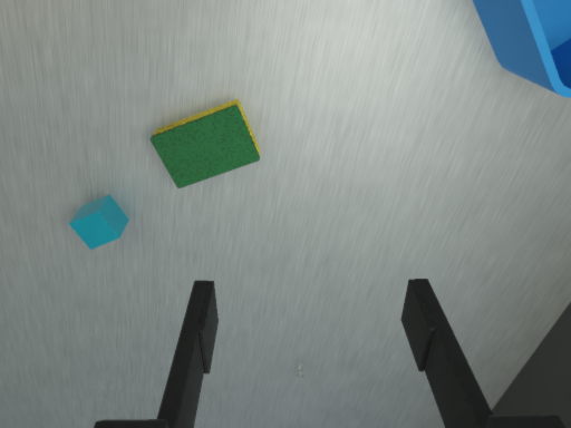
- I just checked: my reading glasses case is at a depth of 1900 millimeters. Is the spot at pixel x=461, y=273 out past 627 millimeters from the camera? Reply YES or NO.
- NO
